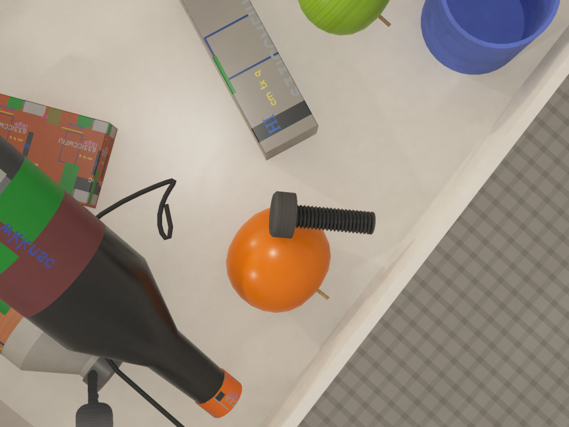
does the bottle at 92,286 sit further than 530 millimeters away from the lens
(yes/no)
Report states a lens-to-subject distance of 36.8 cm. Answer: no
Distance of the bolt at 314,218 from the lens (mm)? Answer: around 403 millimeters
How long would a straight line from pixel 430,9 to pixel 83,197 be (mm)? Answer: around 210 millimeters
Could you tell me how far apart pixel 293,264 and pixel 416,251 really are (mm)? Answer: around 63 millimeters
